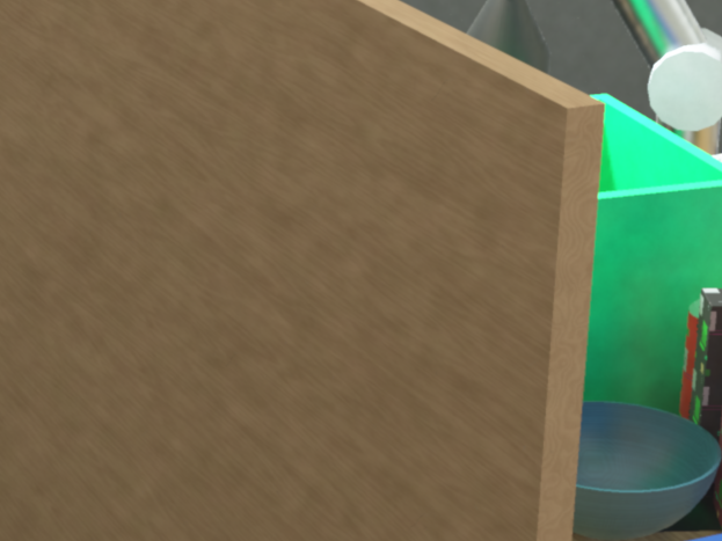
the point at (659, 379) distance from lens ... 204.8 cm
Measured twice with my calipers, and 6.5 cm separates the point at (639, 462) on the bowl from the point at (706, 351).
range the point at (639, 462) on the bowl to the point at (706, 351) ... 6.5 cm
